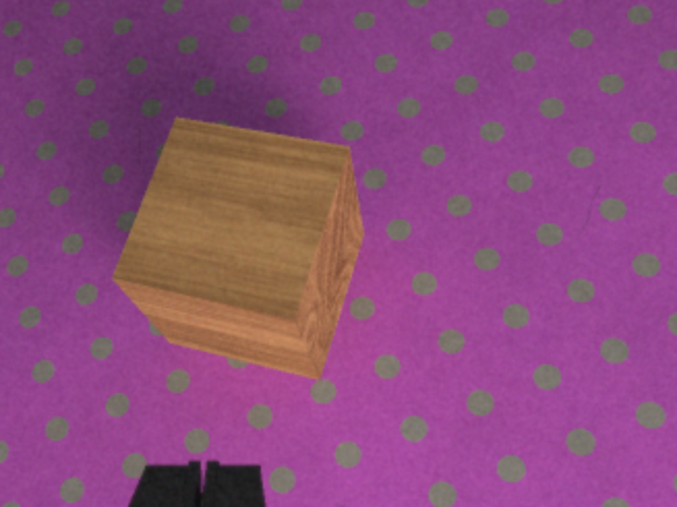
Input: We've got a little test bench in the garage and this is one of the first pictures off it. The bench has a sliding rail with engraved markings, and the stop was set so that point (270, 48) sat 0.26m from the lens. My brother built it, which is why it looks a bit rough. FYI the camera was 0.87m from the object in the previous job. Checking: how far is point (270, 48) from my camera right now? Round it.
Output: 0.26m
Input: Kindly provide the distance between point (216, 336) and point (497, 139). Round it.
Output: 0.1m
